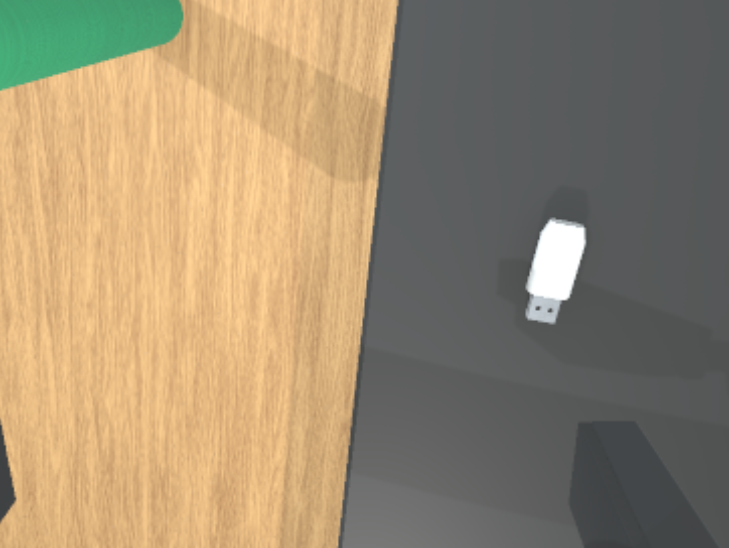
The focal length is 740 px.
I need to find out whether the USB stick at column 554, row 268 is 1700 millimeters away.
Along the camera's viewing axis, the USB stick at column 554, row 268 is 297 millimeters out.
